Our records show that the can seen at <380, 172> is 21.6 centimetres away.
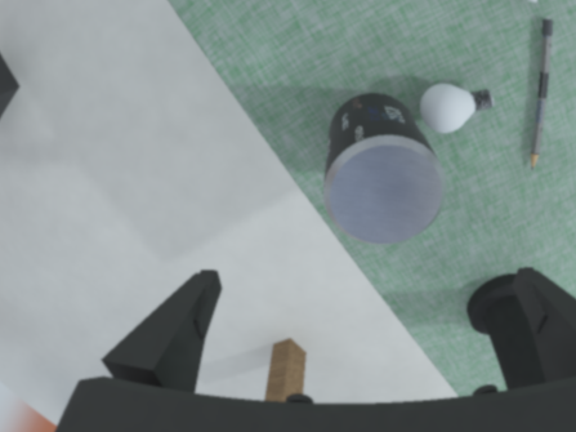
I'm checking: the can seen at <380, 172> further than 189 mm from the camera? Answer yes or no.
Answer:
yes
